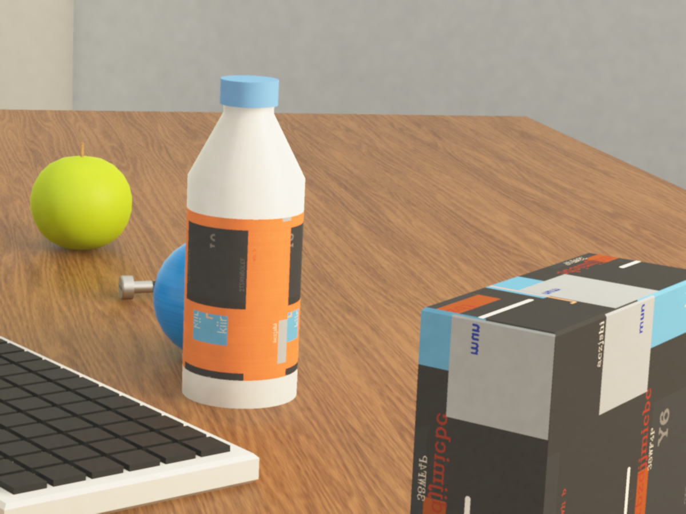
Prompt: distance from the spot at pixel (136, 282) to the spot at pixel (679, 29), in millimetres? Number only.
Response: 2519

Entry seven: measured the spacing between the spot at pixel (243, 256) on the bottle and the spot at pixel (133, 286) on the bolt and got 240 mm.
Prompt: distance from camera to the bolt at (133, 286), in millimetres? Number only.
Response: 1145

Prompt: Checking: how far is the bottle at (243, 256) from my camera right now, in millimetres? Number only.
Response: 920

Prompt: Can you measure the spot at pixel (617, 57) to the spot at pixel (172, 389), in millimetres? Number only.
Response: 2688

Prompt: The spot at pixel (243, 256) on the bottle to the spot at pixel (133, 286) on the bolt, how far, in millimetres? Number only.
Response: 240

